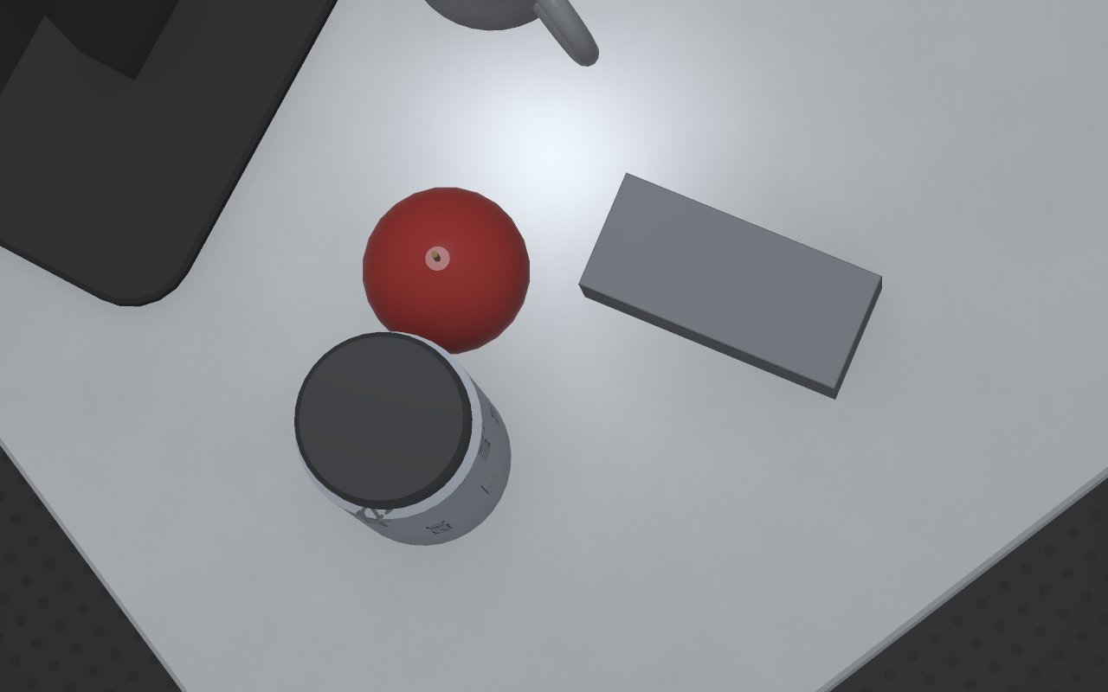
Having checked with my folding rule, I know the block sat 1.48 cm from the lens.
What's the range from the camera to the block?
I think there's been a mix-up: it looks like 1.48 m, not 1.48 cm.
